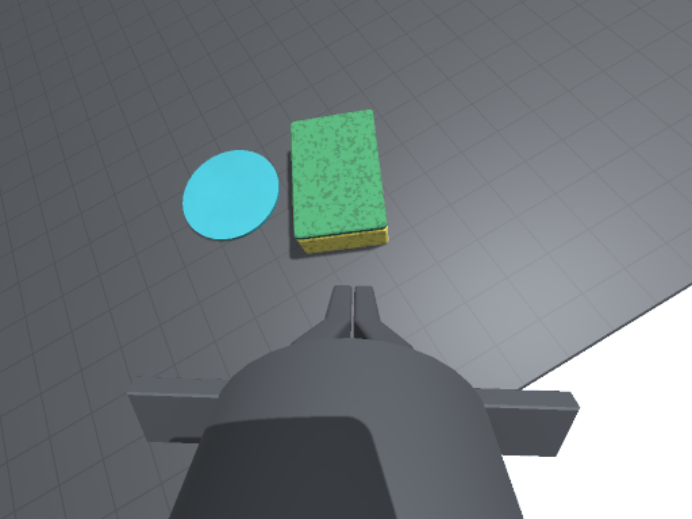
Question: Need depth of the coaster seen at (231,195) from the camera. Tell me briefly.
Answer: 325 mm or so.

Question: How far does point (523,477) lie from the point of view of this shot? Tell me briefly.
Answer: About 855 mm.

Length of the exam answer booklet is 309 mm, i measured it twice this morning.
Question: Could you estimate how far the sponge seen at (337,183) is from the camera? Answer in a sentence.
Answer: It's roughly 277 mm from the lens.

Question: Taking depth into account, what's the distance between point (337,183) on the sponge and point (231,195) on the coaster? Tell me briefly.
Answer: 106 mm or so.

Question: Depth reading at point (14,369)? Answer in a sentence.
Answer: Its depth is about 304 mm.

